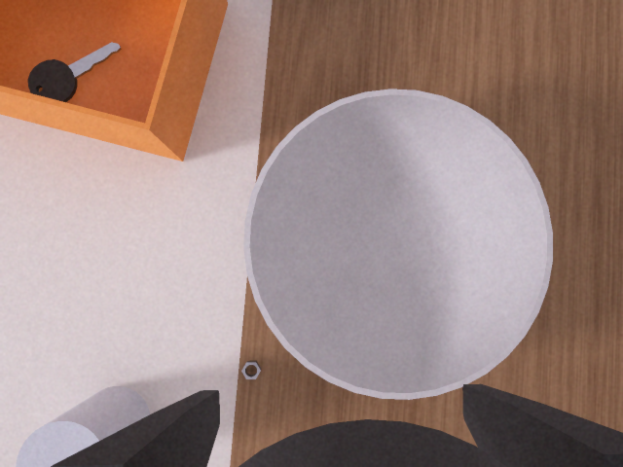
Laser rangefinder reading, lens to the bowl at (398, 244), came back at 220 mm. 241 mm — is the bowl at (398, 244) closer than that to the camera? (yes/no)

Yes.

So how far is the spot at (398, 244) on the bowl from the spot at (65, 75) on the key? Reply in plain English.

177 mm

